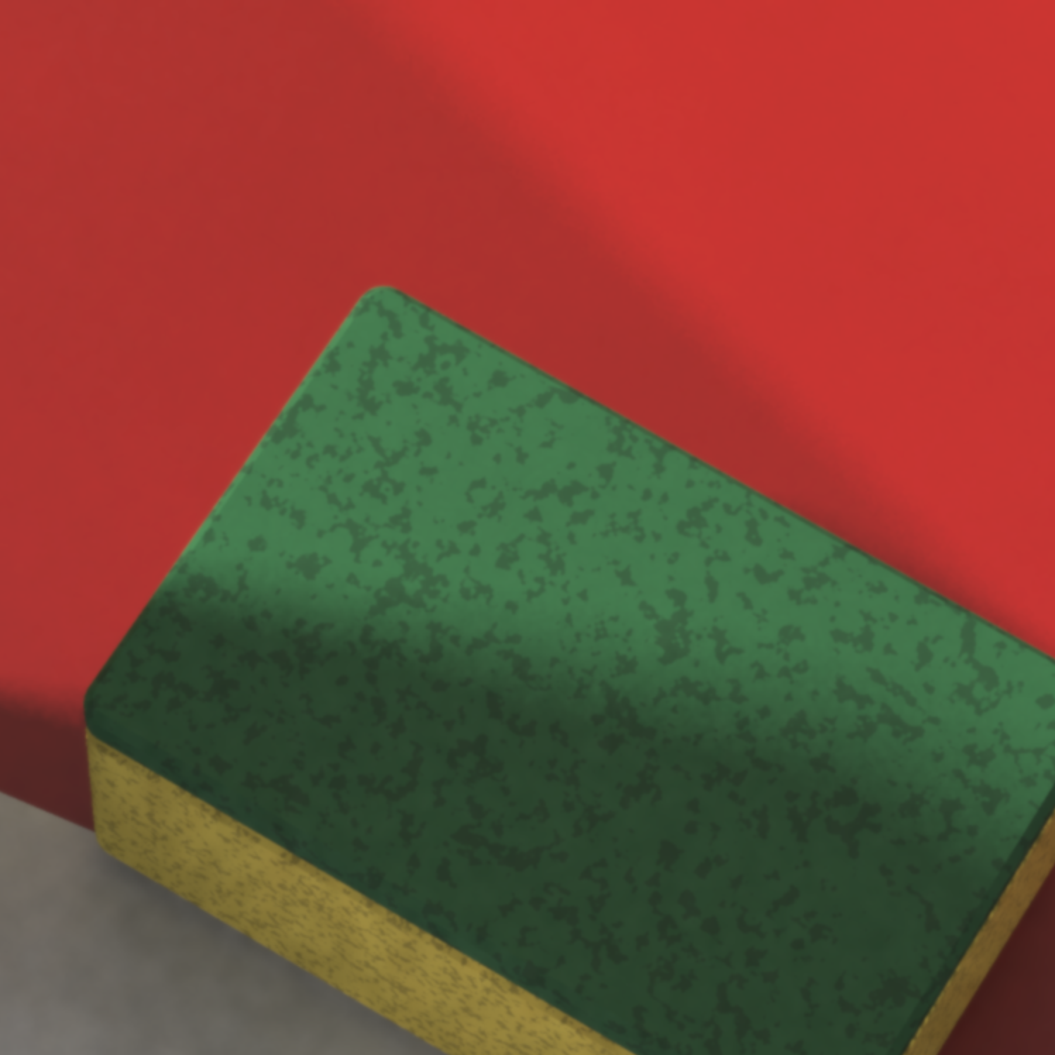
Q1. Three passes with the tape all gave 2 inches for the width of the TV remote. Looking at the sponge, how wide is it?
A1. ~3.7 inches

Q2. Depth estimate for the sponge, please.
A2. ~23.1 inches

